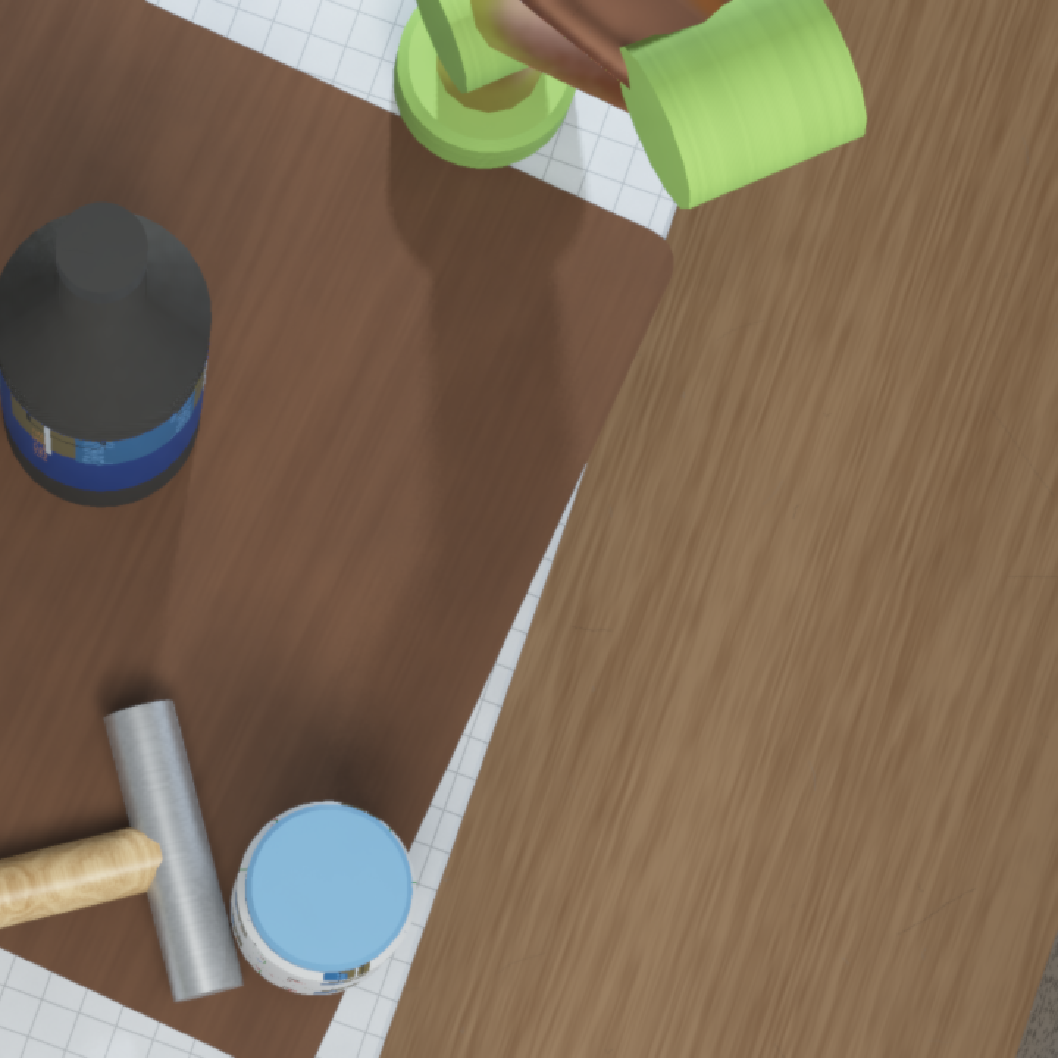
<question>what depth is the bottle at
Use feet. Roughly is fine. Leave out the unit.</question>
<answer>5</answer>
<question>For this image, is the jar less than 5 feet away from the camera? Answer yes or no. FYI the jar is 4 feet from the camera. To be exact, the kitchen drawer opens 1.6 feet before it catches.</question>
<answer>Yes</answer>
